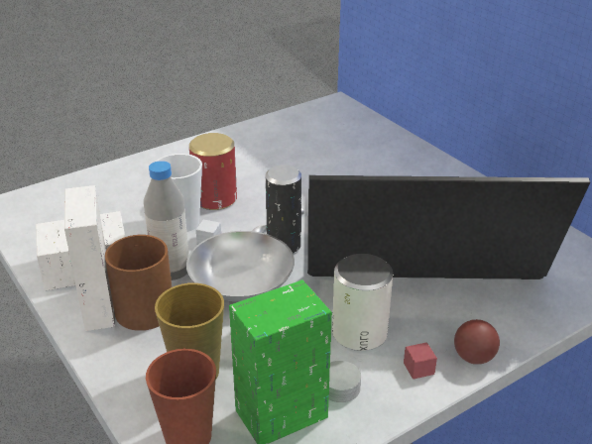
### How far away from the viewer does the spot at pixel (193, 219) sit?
~1234 mm

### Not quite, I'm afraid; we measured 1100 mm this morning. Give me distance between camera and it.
1100 mm

